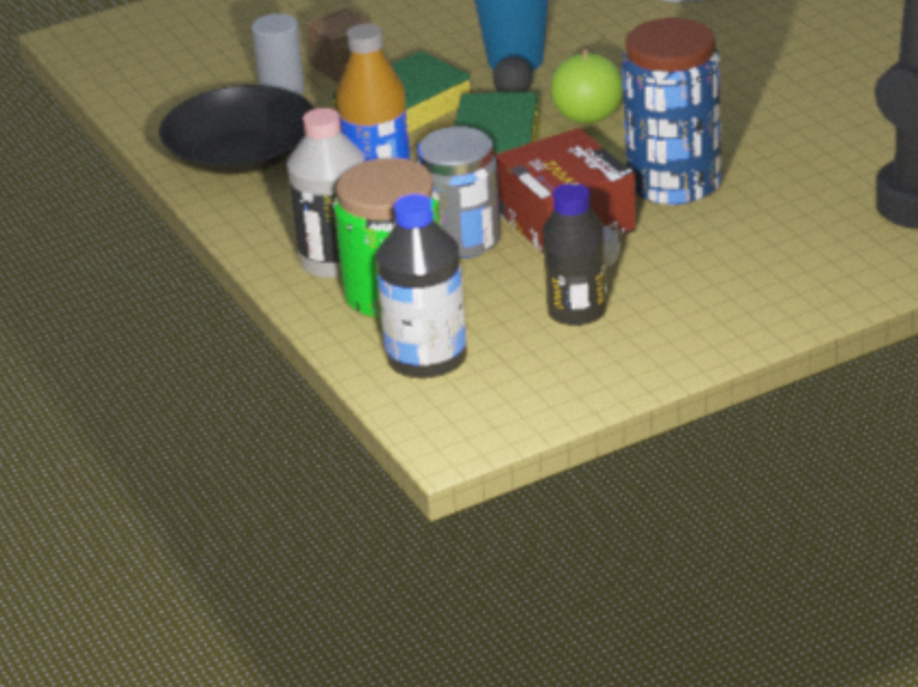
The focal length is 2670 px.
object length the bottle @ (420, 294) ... 0.16 m
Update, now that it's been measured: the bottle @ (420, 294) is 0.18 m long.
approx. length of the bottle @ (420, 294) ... 0.18 m
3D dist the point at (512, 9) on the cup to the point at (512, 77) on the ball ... 0.08 m
